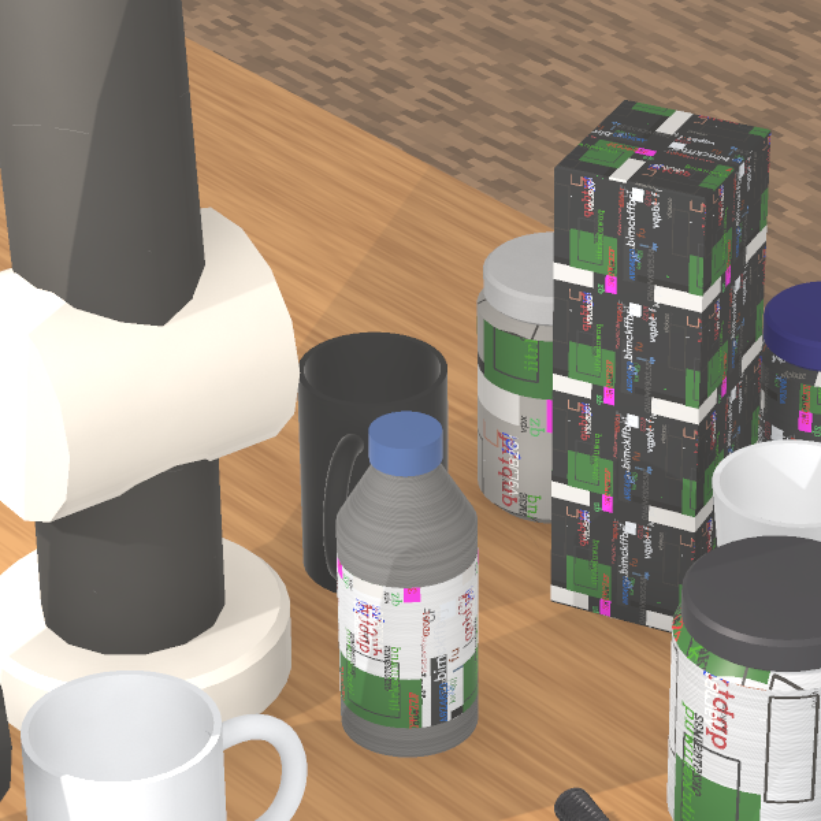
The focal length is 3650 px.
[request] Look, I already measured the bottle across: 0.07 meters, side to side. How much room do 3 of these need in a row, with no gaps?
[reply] 0.21 meters.
